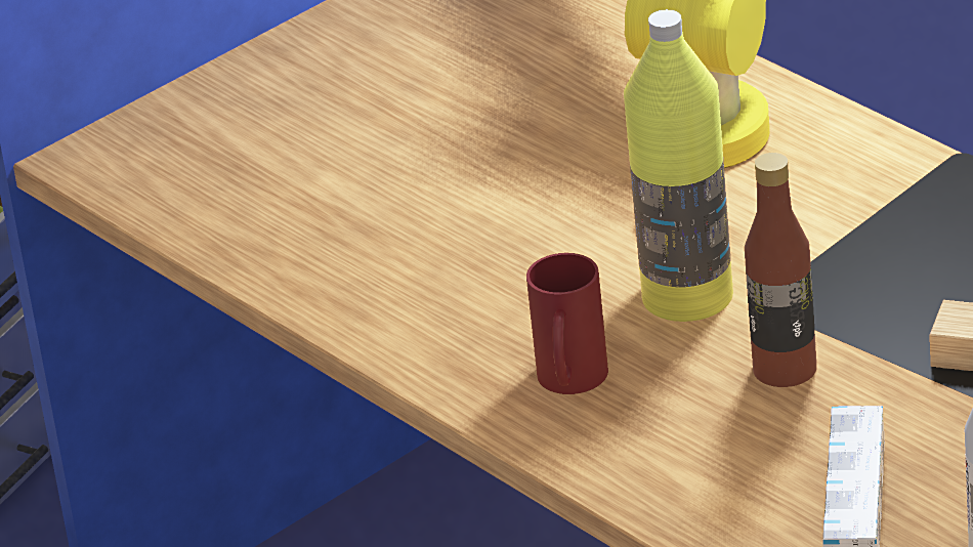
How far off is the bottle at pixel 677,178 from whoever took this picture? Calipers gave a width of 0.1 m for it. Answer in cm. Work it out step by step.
True span = 10.0 cm (from the question)
Opposite edges: (630, 169), (723, 162)
Span in pixels = sqrt((723 - 630)^2 + (169 - 162)^2) = 93 px
Focal length: about 4040 px
Distance from the camera = focal length * true span / span in pixels = 4040 * 10.0 / 93 = 434.4 cm
